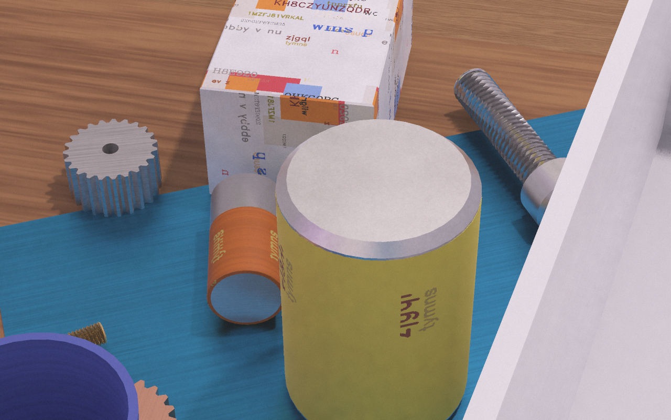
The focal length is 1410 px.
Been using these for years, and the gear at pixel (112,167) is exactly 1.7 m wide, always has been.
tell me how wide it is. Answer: I think there's been a mix-up: it looks like 1.7 inches, not 1.7 m.
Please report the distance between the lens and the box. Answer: ~24.5 inches
